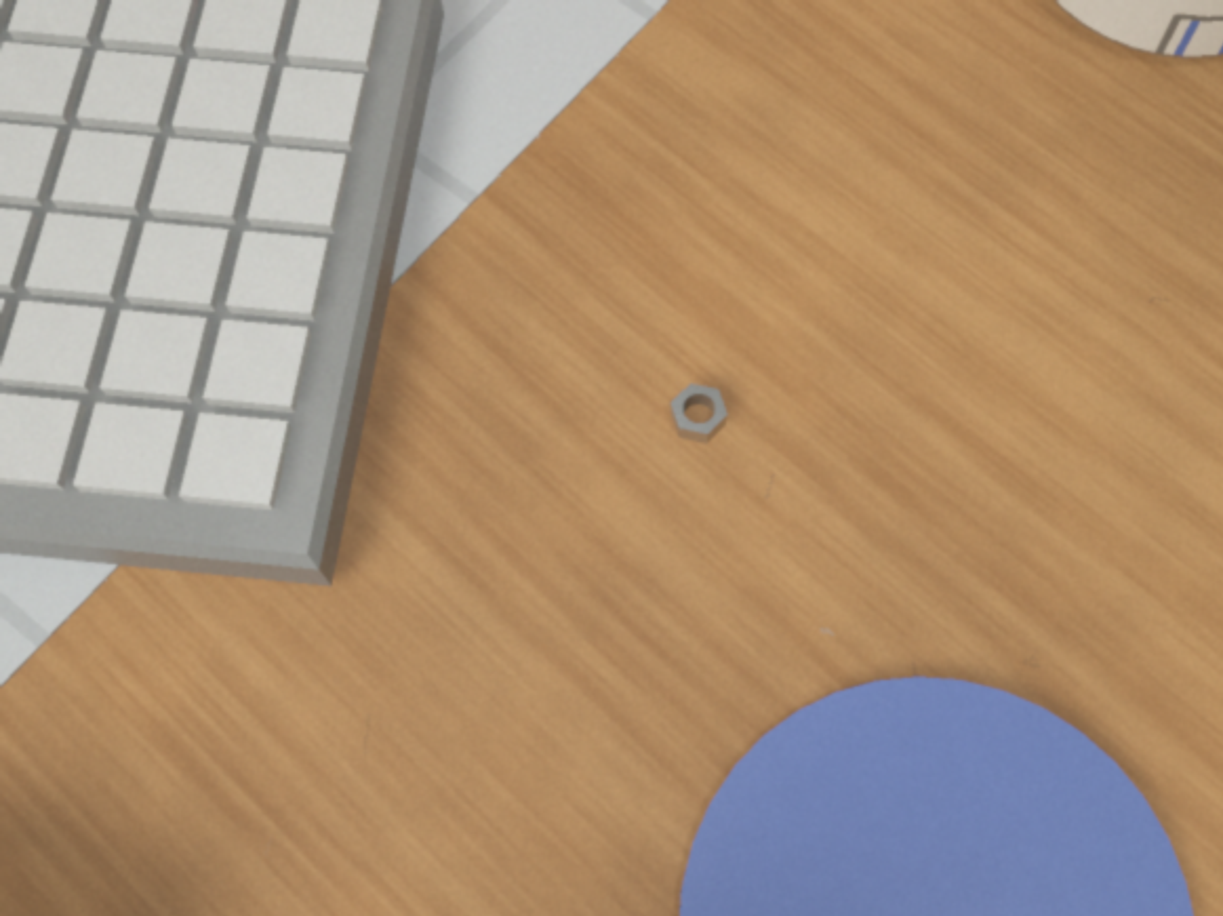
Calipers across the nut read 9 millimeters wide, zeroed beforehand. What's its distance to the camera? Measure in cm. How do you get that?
Physical size ≈ 0.9 cm (as stated)
Edges: (672, 413), (725, 413)
Apparent size = 725 − 672 = 53 px
Focal length ≈ 1360 px
Distance from the camera = focal length × physical size ÷ apparent size = 1360 × 0.9 ÷ 53 = 23.1 cm
